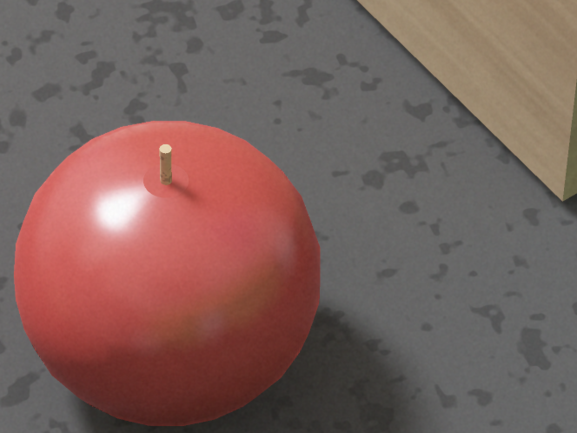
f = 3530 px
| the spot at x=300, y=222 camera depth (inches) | 29.7 |
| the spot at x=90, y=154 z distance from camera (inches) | 29.7 |
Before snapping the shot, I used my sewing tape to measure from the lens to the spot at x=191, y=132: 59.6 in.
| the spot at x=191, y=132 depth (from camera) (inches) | 59.6 |
